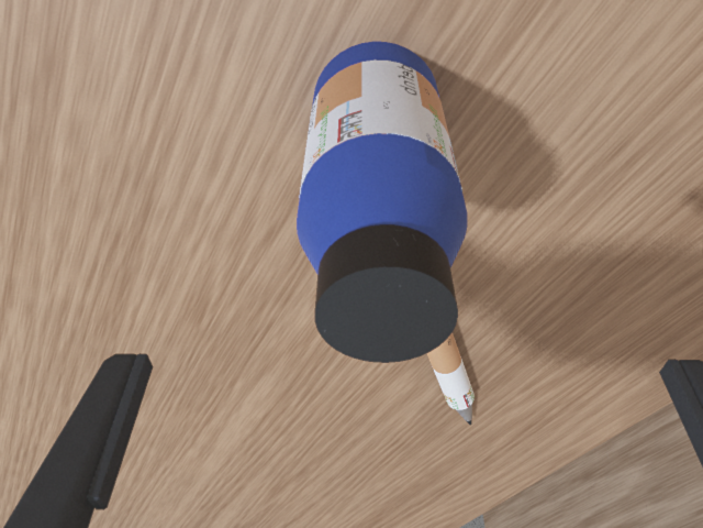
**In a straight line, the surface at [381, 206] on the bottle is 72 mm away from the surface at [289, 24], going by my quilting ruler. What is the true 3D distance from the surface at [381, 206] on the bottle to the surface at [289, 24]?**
72 mm

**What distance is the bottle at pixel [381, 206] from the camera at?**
around 98 mm

